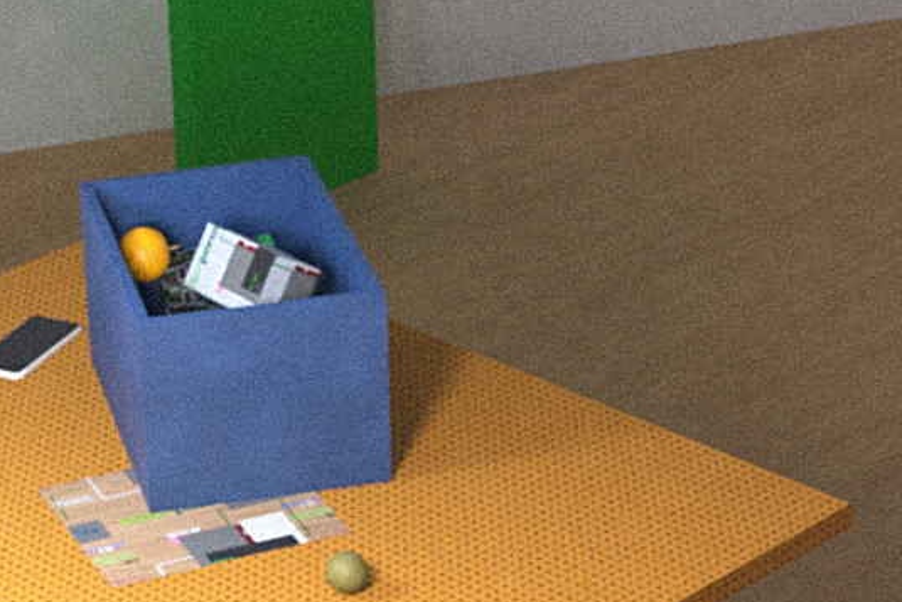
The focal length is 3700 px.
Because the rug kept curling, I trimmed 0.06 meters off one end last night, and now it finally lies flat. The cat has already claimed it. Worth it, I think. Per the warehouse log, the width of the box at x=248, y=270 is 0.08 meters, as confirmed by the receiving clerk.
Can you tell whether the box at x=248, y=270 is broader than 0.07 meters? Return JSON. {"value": true}
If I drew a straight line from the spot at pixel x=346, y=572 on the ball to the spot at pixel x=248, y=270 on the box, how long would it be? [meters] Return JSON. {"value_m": 0.46}
